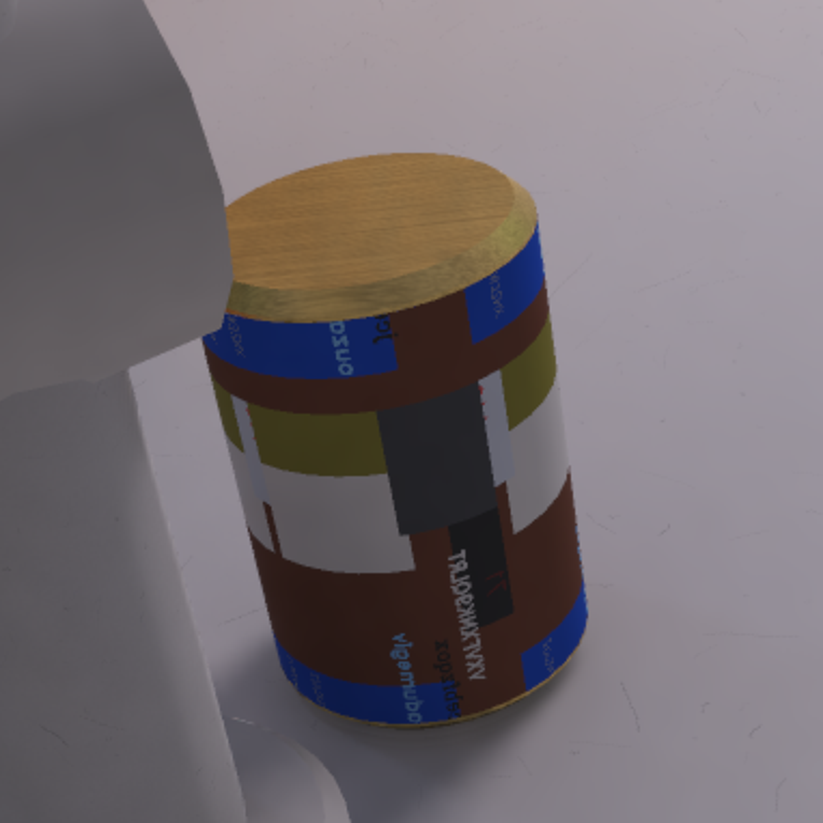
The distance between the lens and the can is 0.365m.
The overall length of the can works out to 0.126m.
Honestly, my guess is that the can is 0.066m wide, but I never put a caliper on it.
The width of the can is 0.071m.
